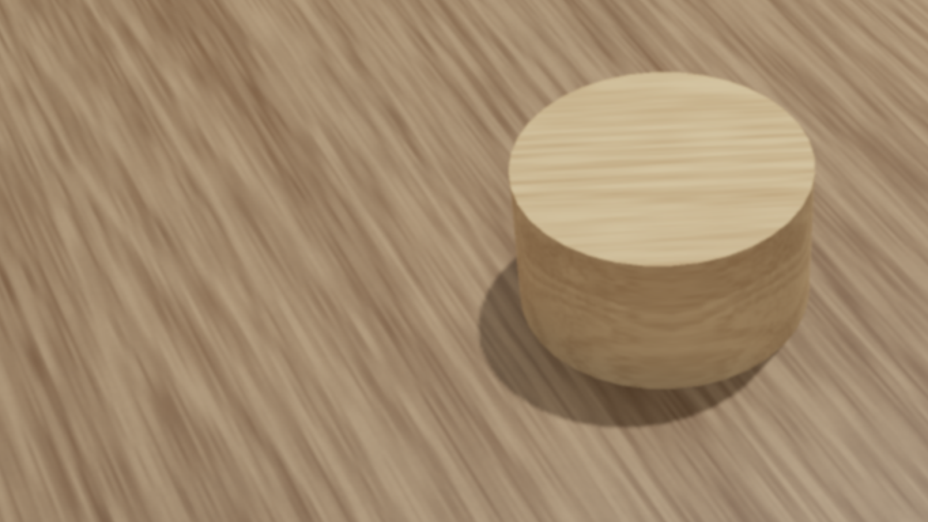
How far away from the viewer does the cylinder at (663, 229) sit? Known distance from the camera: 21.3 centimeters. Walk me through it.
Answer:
Distance from the camera ≈ 21.3 cm (your figure)
Answer: 21.3 cm
